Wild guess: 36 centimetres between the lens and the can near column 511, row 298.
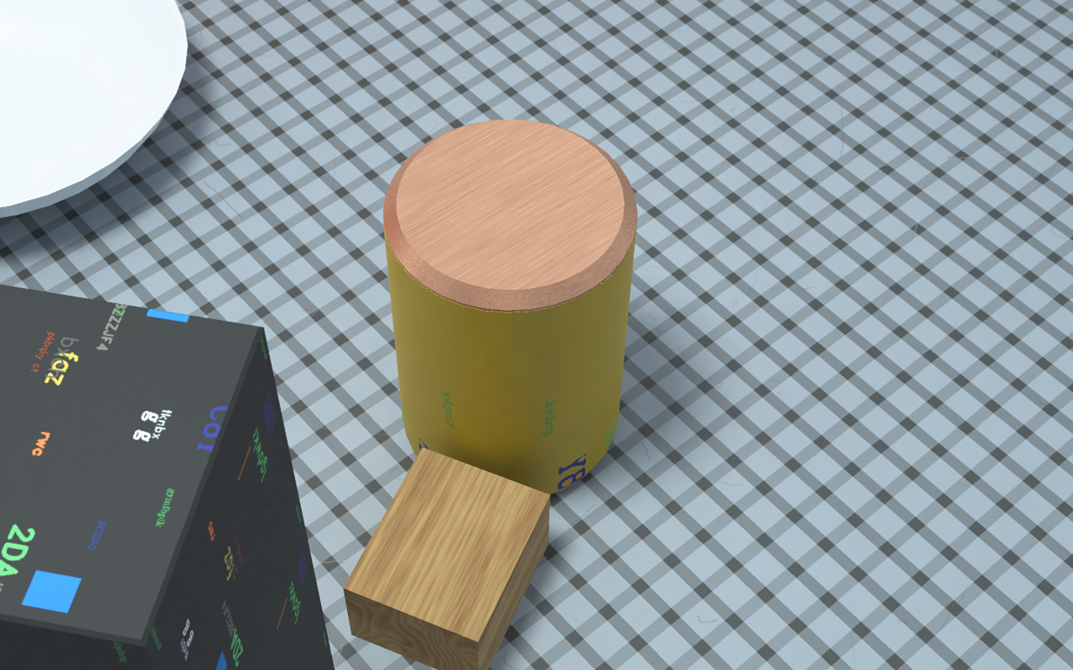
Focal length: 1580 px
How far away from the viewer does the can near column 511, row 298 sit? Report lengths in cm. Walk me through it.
Real size ≈ 7.1 cm
Endpoints: (390, 293), (627, 315)
Apparent size = √((627 − 390)² + (315 − 293)²) = 238 px
Distance = focal length × real size ÷ apparent size = 1580 × 7.1 ÷ 238 = 47.1 cm
